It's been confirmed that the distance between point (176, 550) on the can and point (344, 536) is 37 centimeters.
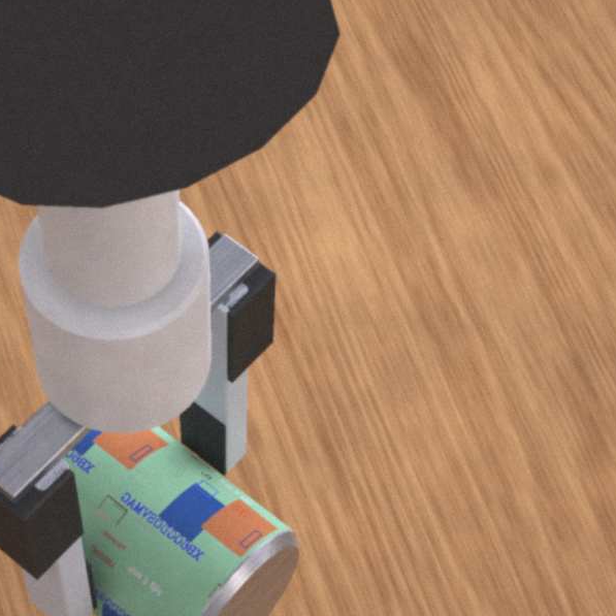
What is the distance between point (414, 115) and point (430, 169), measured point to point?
4.5 centimeters

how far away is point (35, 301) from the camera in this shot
55.7 centimeters

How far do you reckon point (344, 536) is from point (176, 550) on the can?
37 centimeters

